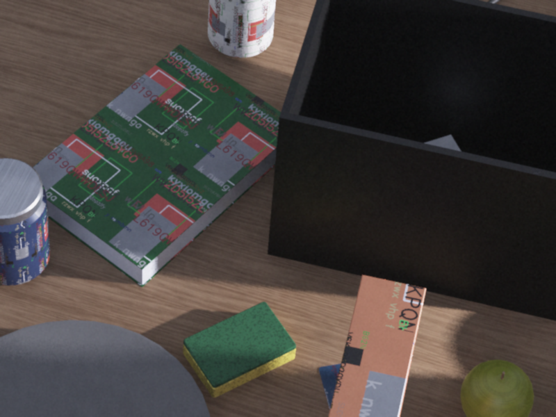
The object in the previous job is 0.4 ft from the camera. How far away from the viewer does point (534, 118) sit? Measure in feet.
6.6 ft
